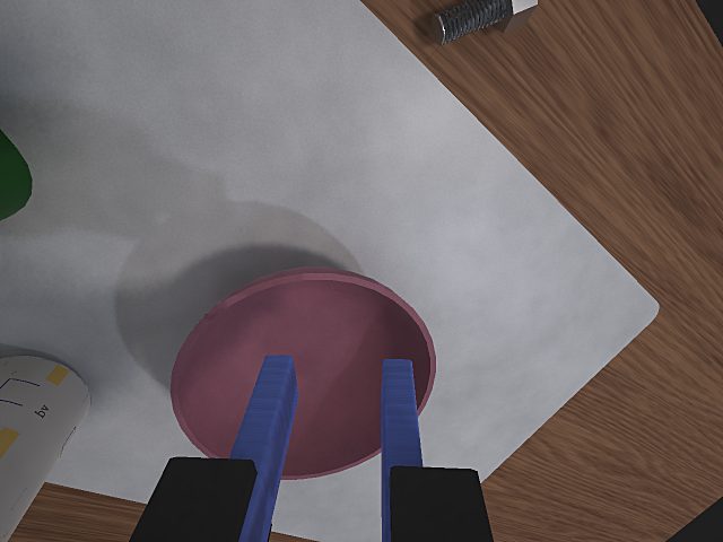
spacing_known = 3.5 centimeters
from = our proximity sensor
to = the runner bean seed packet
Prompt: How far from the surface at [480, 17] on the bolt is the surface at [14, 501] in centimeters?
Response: 26.4

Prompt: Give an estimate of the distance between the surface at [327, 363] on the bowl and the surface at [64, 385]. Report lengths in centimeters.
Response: 13.1

